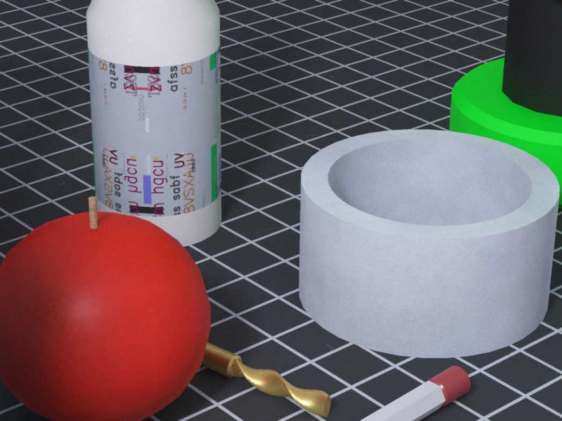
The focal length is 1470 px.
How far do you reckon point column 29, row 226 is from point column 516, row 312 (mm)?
211 mm
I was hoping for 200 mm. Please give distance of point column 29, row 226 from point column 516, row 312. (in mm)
211 mm
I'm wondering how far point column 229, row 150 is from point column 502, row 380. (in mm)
220 mm
